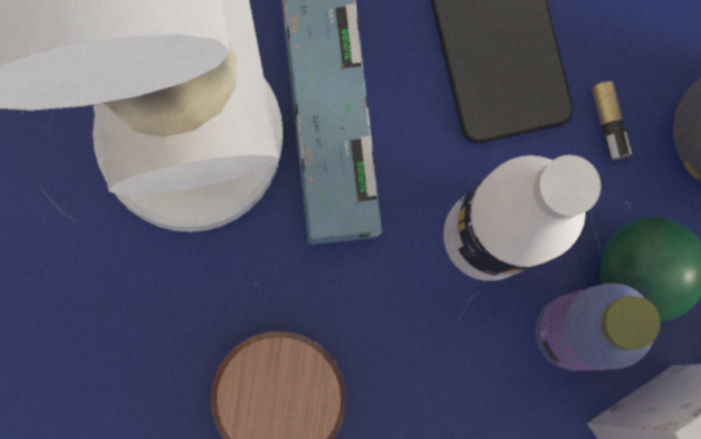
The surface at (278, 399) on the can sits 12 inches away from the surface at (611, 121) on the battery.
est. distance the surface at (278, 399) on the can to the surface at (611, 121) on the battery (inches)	12
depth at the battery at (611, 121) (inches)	39.4
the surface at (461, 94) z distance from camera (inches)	39.5
